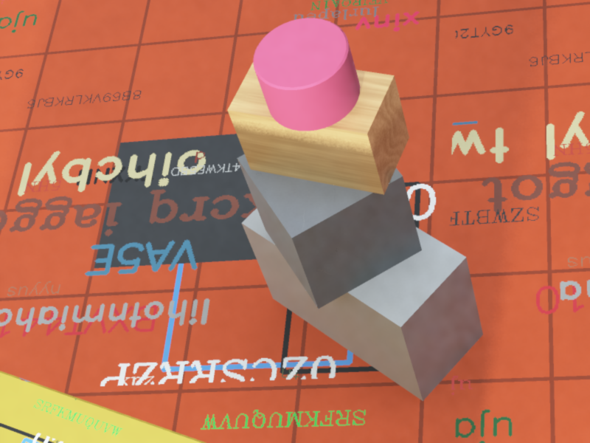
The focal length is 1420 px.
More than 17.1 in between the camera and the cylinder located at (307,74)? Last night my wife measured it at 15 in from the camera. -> No
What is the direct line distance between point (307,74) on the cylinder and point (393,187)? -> Approximately 2 in
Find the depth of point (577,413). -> Approximately 17.5 in
